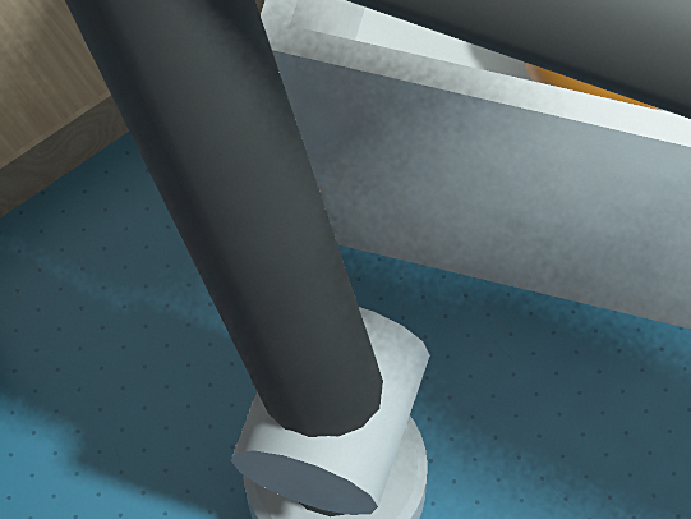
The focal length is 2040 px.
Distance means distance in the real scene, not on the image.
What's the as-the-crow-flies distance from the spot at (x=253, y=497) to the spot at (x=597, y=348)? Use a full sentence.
The 3D distance between the spot at (x=253, y=497) and the spot at (x=597, y=348) comes to 16.8 cm.
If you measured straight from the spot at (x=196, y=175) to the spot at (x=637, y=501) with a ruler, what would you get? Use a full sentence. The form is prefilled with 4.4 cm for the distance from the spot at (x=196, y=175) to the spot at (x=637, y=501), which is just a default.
In the real scene, the spot at (x=196, y=175) and the spot at (x=637, y=501) are separated by 37.2 cm, point to point.
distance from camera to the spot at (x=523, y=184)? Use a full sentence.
The distance from the camera to the spot at (x=523, y=184) is 80.3 cm.
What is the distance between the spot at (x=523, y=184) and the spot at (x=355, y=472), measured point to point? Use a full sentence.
The vector from the spot at (x=523, y=184) to the spot at (x=355, y=472) has a length of 14.1 cm.
